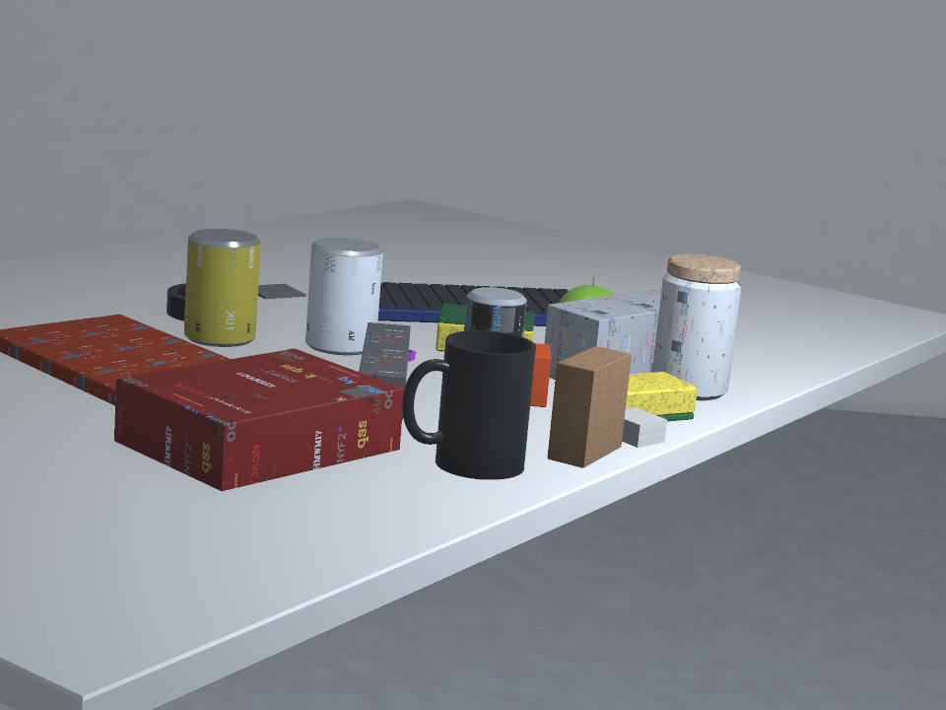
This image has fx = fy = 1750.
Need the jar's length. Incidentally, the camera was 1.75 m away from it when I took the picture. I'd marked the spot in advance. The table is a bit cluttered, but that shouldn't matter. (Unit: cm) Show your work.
Distance ≈ 175.0 cm (as stated)
Opposite edges: (689, 383), (705, 255)
Size in pixels = √((705 − 689)² + (383 − 255)²) = 129 px
Actual size = distance × size in pixels / focal length = 175.0 × 129 / 1750 = 12.9 cm
